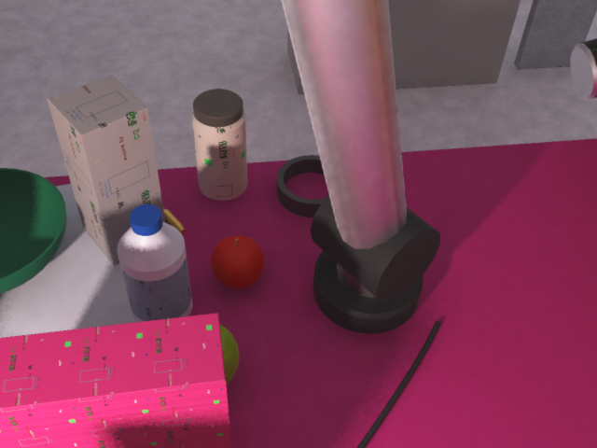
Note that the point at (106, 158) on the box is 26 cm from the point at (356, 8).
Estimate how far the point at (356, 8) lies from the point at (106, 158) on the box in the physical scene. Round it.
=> 26 cm
